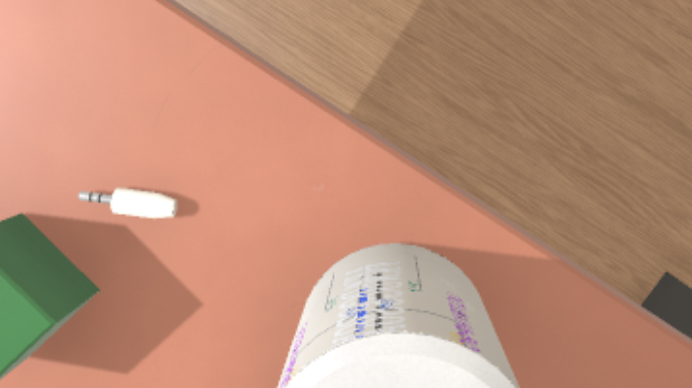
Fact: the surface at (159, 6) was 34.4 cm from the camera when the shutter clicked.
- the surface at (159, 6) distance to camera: 34.4 cm
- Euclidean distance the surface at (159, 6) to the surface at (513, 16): 106.3 cm
